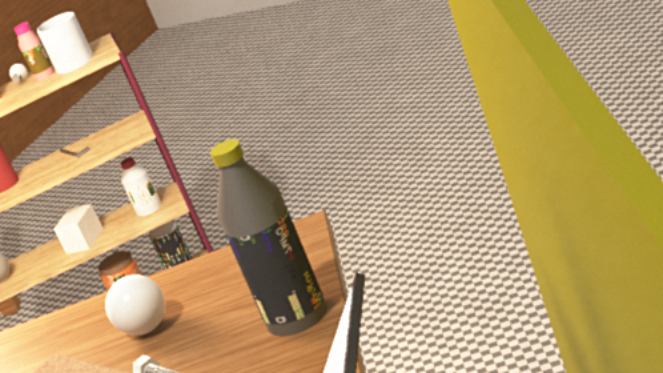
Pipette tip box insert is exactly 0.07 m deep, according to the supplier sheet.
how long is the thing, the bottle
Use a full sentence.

The longest visible dimension of the bottle is 0.21 m.

